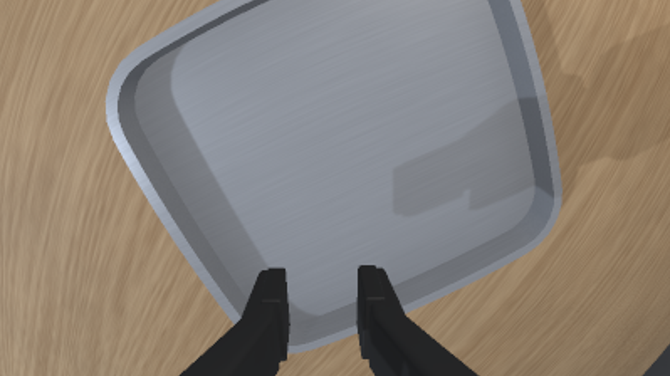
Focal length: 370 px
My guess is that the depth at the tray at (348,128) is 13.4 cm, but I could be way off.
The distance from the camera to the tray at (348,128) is 15.3 cm.
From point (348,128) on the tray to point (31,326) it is 24.7 cm.
